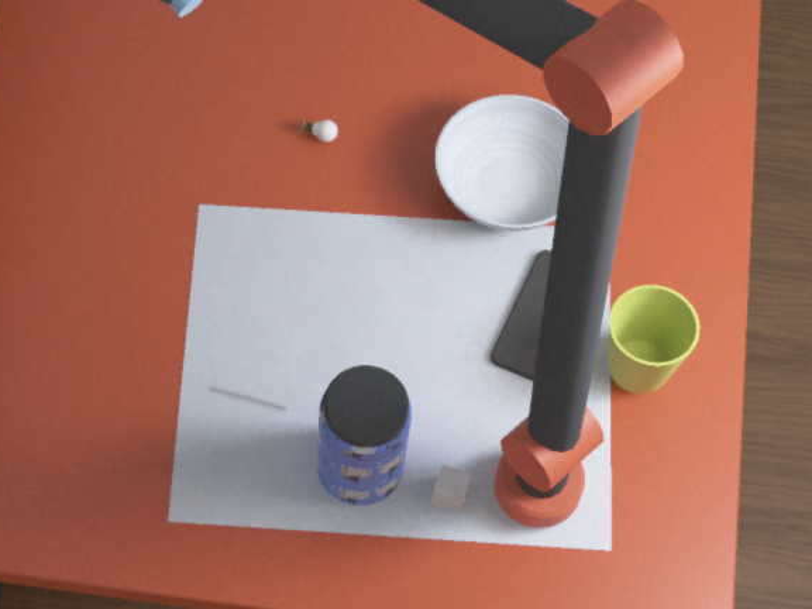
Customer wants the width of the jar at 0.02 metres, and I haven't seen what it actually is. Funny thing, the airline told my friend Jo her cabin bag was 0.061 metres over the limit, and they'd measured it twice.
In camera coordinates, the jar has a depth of 1.9 metres.
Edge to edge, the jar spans 0.08 metres.
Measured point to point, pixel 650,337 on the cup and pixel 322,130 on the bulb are 0.41 metres apart.
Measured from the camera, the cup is 2.1 metres away.
